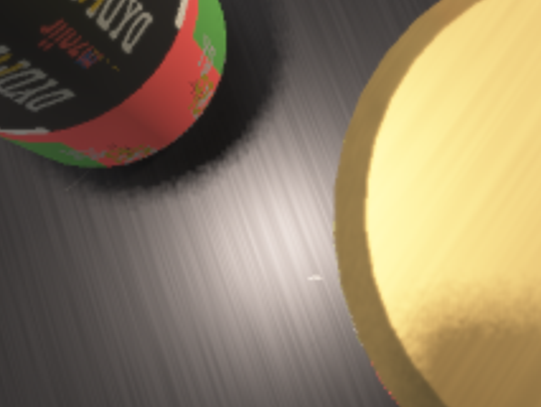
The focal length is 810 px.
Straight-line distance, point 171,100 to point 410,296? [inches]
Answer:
4.7
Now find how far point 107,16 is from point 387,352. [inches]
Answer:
3.3
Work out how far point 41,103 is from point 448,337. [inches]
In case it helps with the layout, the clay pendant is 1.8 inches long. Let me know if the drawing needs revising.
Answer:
4
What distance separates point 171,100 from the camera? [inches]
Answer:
7.6
